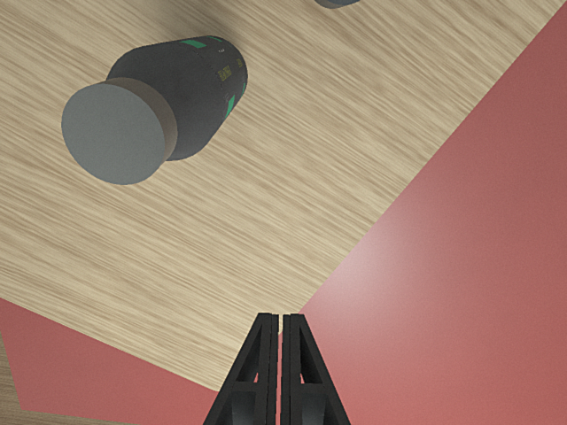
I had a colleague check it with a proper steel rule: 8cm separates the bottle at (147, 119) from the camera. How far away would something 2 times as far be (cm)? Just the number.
16

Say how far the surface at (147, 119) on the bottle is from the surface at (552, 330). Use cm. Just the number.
27

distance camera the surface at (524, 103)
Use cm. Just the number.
18

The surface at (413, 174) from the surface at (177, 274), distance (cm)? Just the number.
15

